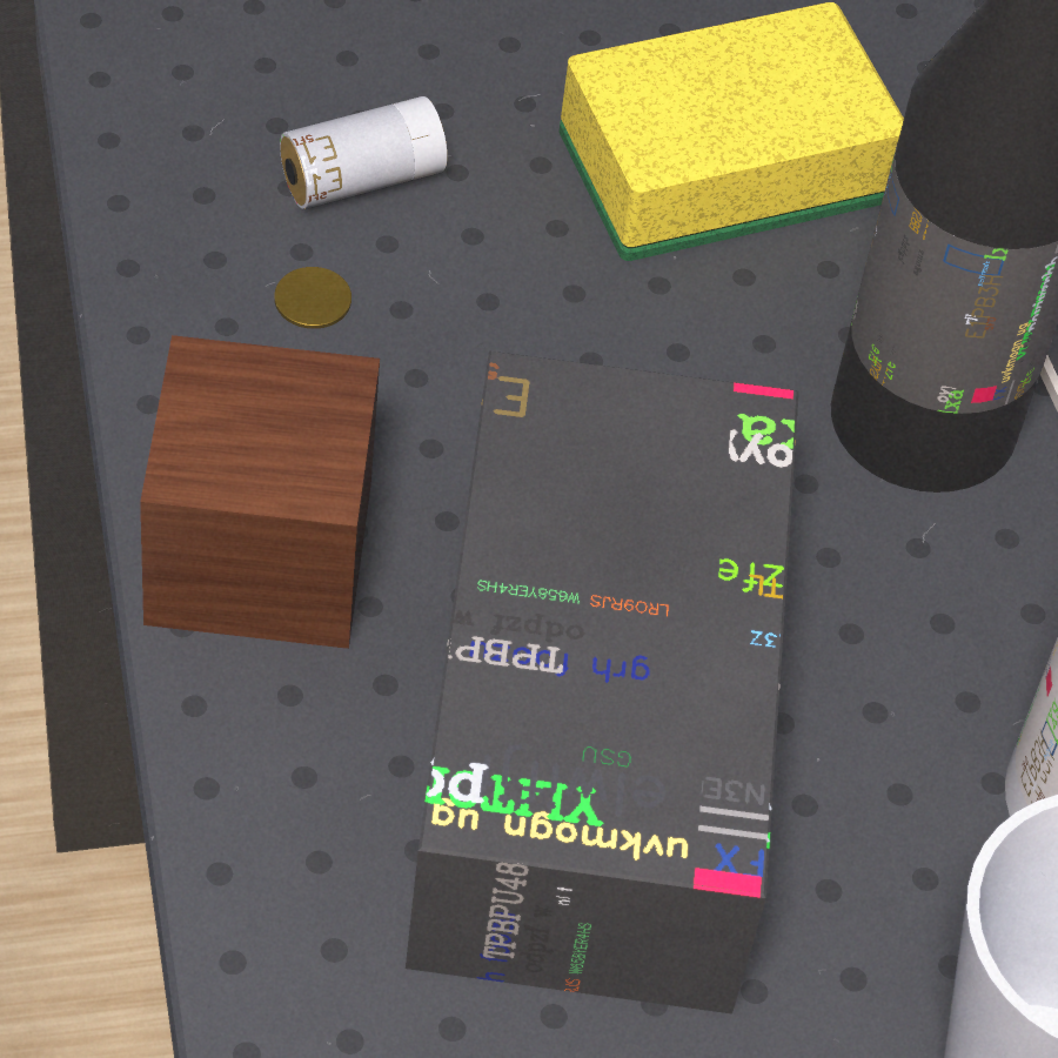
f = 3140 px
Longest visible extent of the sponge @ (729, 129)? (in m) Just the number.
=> 0.11
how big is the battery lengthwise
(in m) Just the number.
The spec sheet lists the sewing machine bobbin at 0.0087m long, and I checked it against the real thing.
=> 0.05
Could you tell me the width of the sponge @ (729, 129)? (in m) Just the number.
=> 0.07
